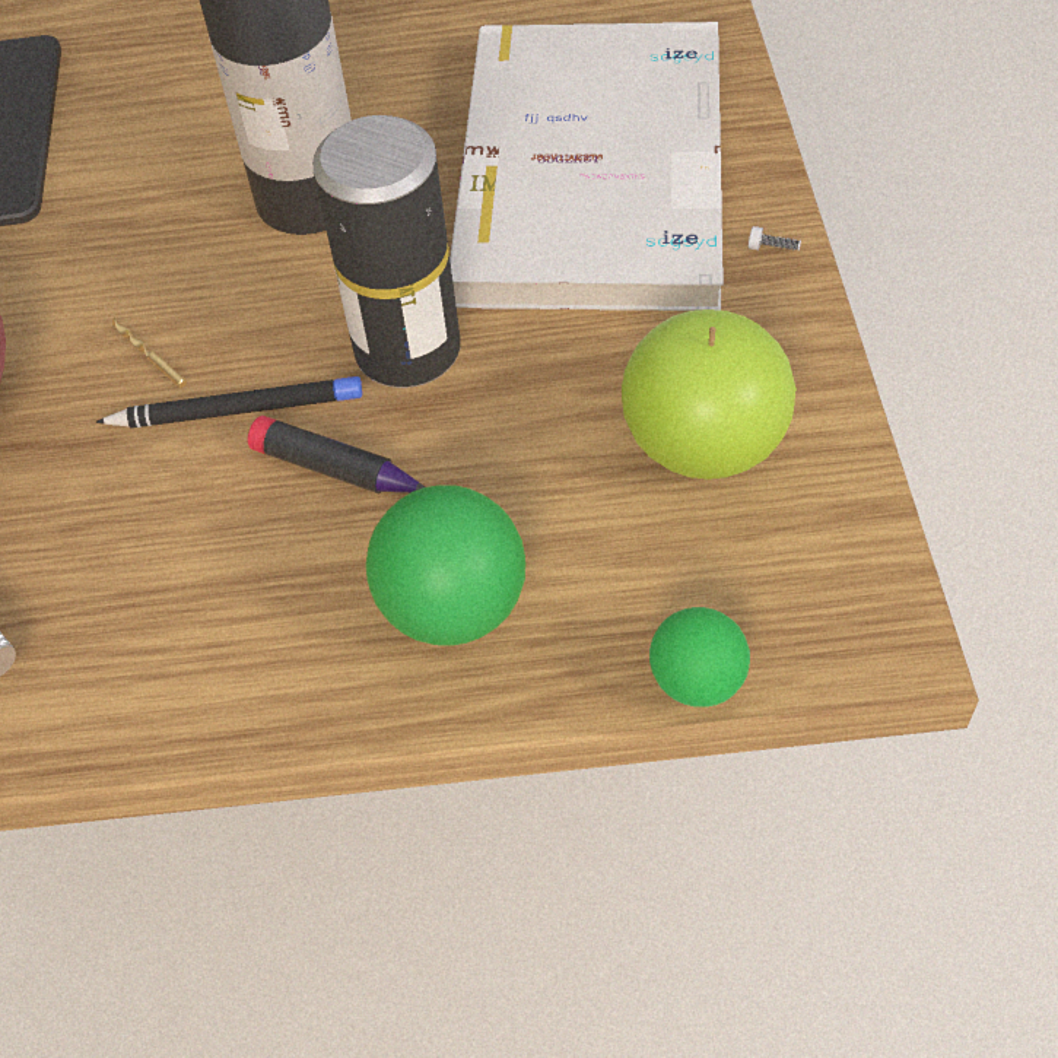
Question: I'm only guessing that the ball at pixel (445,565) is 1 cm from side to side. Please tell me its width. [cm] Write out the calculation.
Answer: Depth ≈ 60.2 cm
Opposite edges: (389, 509), (501, 620)
Apparent size = sqrt((501 - 389)^2 + (620 - 509)^2) = 158 px
Focal length ≈ 1490 px
Physical size = depth * apparent size / focal length = 60.2 * 158 / 1490 = 6.4 cm
